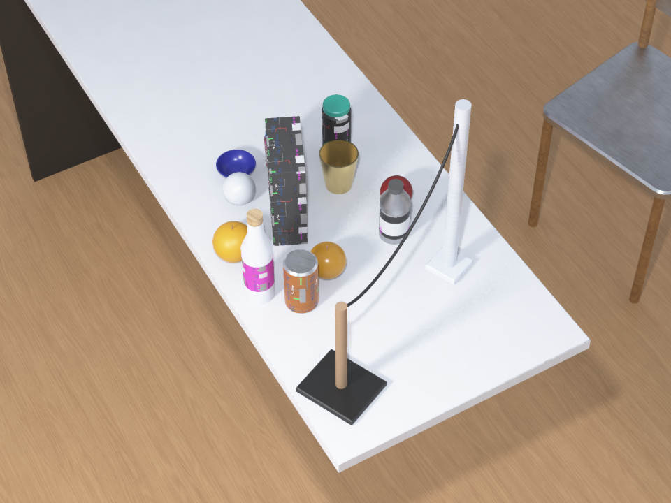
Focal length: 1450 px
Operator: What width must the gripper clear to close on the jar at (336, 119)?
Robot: approx. 6 cm
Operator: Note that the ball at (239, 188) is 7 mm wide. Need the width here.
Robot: 7 mm can't be right. It looks like about 7 cm.
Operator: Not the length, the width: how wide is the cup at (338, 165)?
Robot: approx. 7 cm
